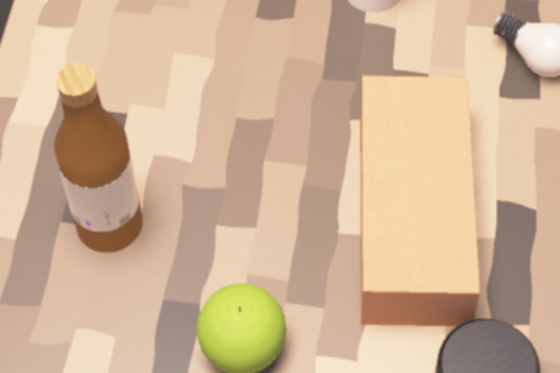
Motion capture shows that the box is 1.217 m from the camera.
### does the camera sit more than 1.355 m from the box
No

